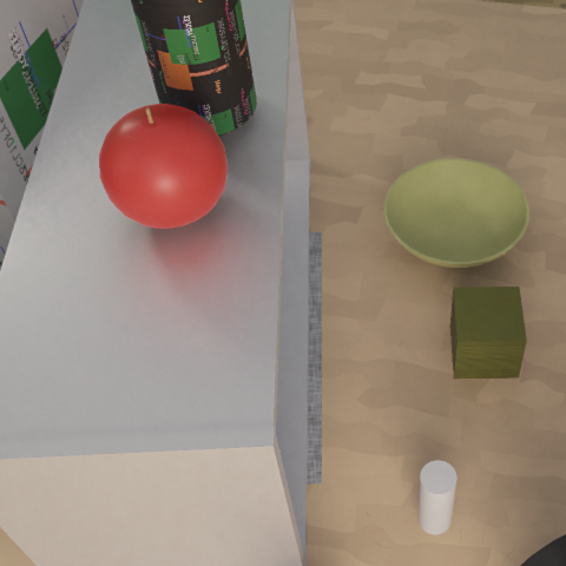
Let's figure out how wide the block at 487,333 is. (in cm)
6.2 centimeters or so.
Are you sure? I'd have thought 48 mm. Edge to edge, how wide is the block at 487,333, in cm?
Probably around 6.2 centimeters.
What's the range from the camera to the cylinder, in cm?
About 59.5 centimeters.
